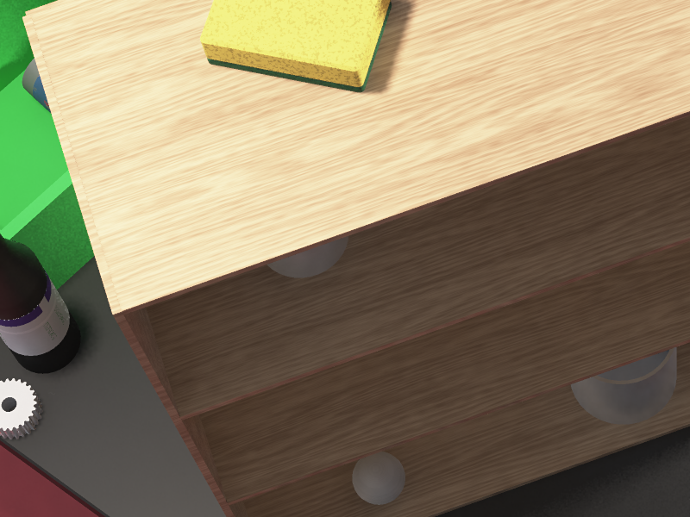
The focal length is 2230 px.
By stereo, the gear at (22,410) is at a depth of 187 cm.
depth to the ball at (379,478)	177 cm
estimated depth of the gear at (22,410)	187 cm
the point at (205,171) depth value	136 cm
